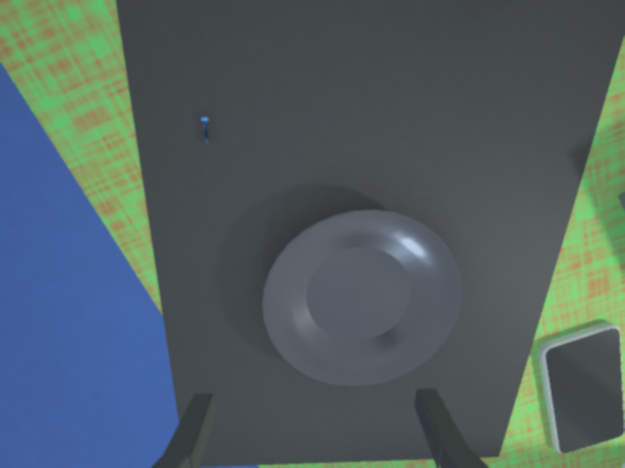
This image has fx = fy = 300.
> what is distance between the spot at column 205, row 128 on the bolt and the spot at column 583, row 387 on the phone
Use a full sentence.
The segment joining the spot at column 205, row 128 on the bolt and the spot at column 583, row 387 on the phone has a length of 42.3cm.
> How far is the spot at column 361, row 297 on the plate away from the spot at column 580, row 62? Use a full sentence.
The 3D distance between the spot at column 361, row 297 on the plate and the spot at column 580, row 62 comes to 23.5cm.
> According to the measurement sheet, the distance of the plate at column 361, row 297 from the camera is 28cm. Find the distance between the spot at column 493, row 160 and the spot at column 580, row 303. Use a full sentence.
The direct distance between the spot at column 493, row 160 and the spot at column 580, row 303 works out to 18cm.
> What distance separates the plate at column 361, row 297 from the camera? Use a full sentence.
Relative to the camera, the plate at column 361, row 297 sits at a depth of 28cm.
